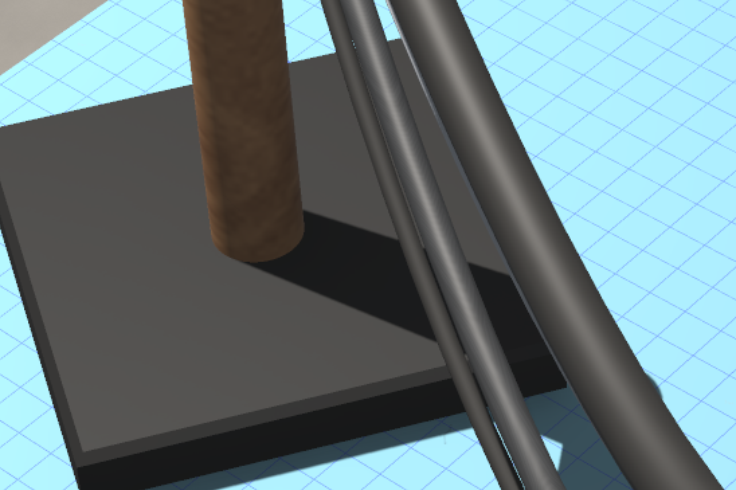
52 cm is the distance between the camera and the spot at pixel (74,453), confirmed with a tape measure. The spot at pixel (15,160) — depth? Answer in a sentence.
The spot at pixel (15,160) sits 57.1 cm from the camera.
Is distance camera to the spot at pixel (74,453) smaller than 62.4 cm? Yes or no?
Yes.
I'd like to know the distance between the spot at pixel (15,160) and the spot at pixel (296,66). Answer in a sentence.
As the crow flies, the spot at pixel (15,160) to the spot at pixel (296,66) is 5.2 cm.
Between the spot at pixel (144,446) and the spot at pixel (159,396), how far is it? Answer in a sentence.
Taking depth into account, the spot at pixel (159,396) and the spot at pixel (144,446) are 1 cm apart.
